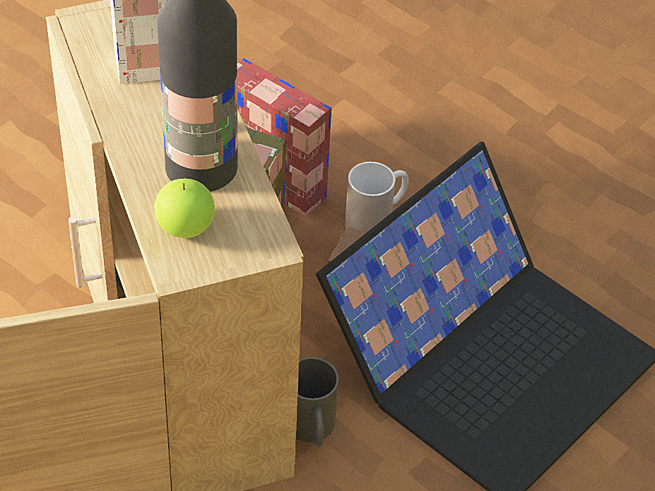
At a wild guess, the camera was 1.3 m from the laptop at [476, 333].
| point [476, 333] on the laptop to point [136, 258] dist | 0.5 m |
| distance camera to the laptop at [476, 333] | 2.3 m |
